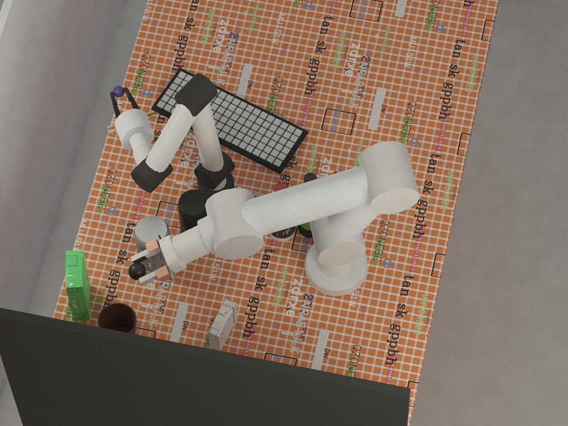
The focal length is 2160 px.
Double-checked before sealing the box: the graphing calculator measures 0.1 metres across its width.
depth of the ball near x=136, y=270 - 4.8 metres
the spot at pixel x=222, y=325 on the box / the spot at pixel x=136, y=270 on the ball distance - 0.2 metres
